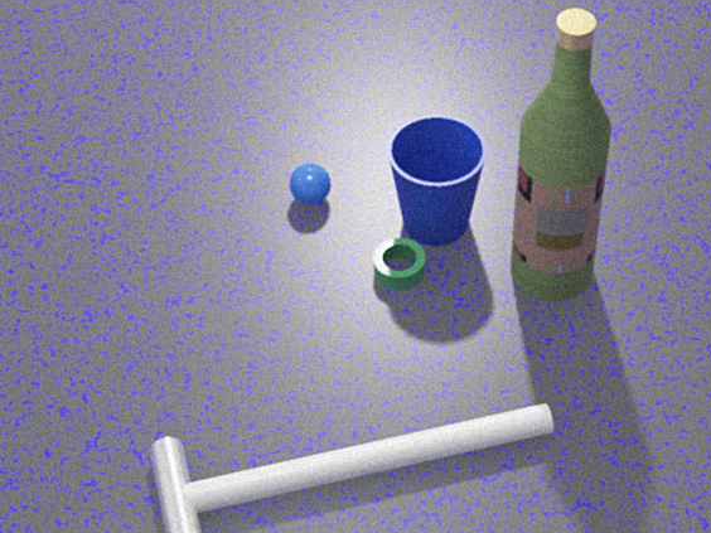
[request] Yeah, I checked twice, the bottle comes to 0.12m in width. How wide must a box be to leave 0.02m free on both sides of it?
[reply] 0.16m
